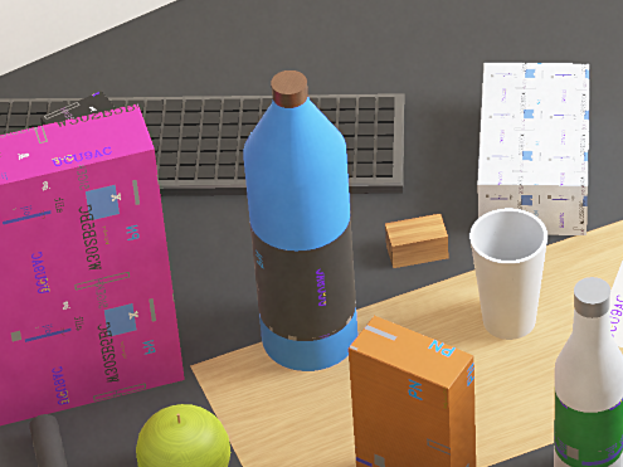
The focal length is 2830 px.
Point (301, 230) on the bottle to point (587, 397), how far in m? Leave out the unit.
0.29
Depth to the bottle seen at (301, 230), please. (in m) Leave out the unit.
2.43
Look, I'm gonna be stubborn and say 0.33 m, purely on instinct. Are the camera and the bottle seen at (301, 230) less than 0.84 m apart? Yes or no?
no
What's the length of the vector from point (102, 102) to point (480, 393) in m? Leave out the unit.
0.44
